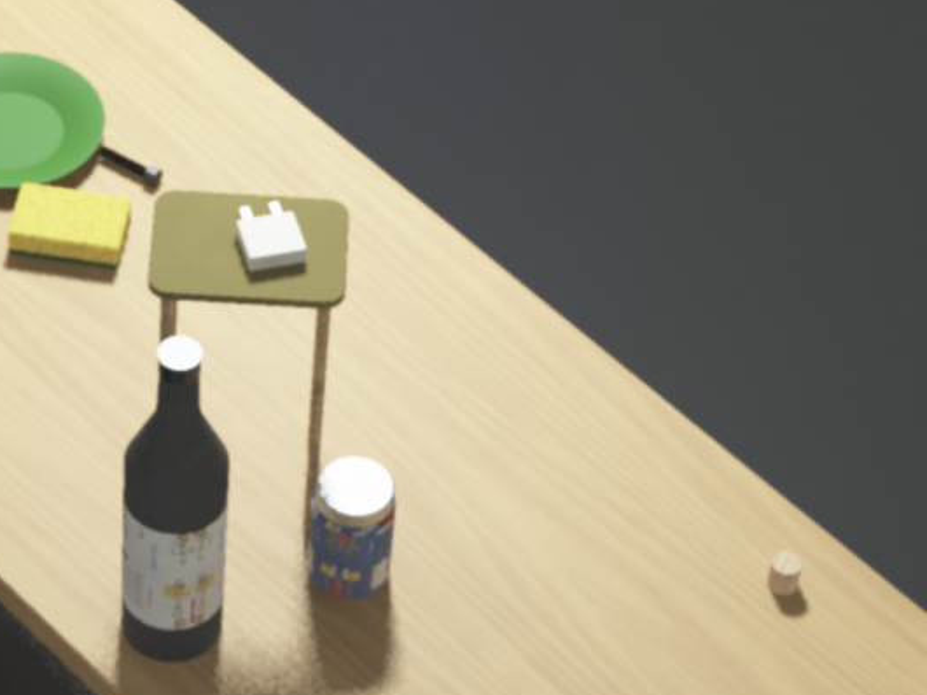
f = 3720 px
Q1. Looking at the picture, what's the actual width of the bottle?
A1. 0.07 m

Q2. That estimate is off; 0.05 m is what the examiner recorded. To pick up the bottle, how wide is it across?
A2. 0.05 m

